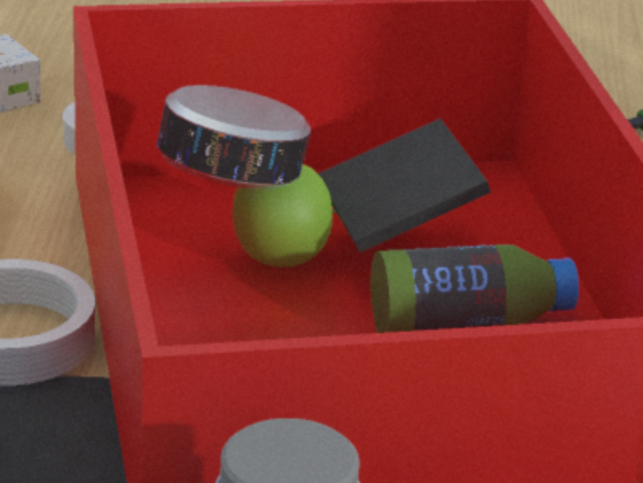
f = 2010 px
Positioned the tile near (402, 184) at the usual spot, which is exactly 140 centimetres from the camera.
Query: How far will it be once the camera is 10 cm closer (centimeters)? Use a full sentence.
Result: Going by the figure you gave, it's 130 cm.
